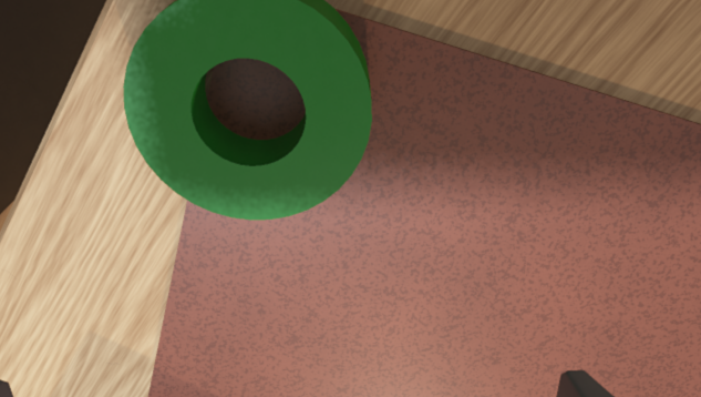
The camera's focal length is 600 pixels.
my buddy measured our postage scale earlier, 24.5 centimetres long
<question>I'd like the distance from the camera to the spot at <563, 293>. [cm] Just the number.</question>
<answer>22.4</answer>
